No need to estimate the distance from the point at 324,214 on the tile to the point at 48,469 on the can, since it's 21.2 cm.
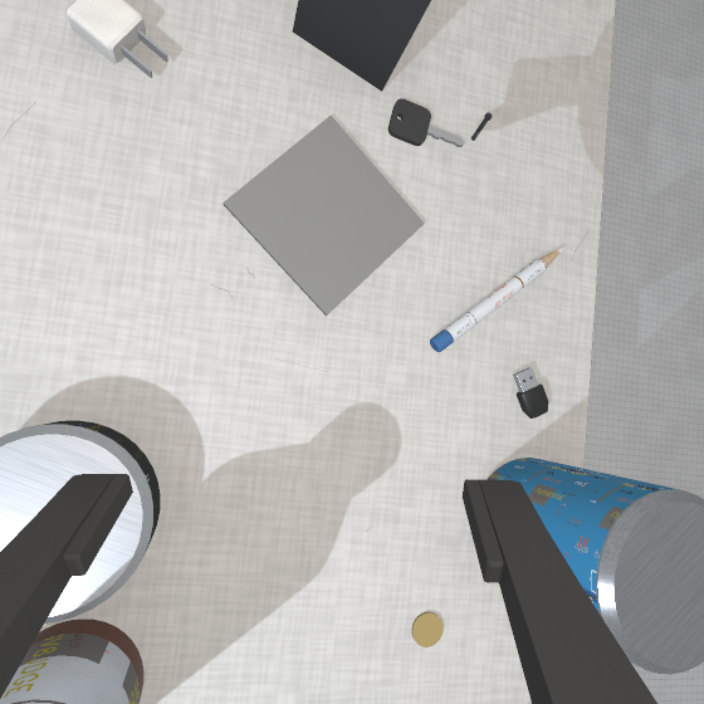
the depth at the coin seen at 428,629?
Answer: Depth: 32.3 cm.
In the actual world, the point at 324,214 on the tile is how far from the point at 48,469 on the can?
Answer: You said it's 21.2 cm.
